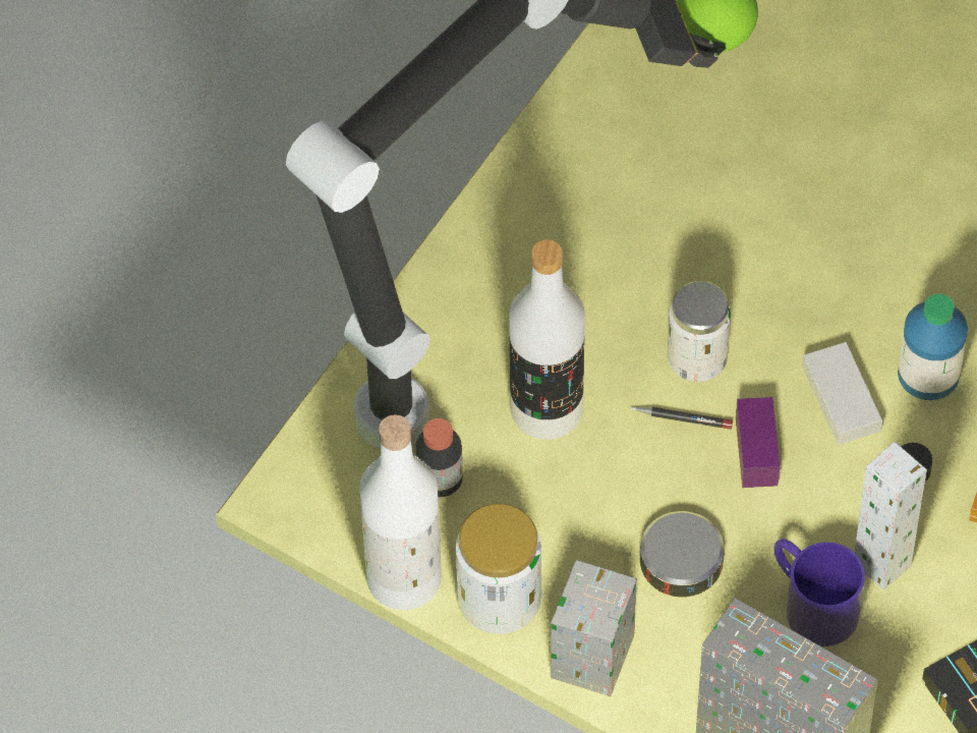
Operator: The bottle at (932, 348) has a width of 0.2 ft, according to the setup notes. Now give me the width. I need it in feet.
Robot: Edge to edge, the bottle at (932, 348) spans 0.2 ft.
